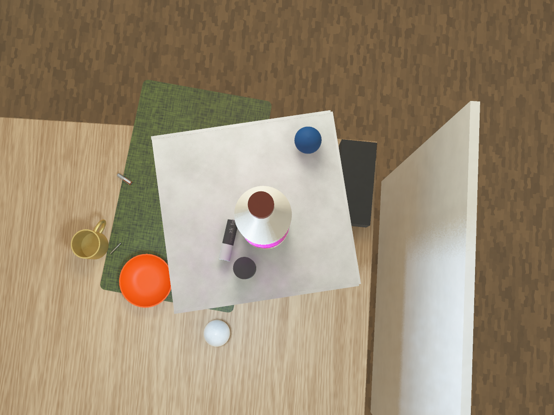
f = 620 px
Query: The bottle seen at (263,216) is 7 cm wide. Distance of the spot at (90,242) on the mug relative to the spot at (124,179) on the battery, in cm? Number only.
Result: 17
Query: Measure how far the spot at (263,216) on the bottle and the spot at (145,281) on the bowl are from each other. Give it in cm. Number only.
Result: 87
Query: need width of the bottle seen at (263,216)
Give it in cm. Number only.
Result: 7
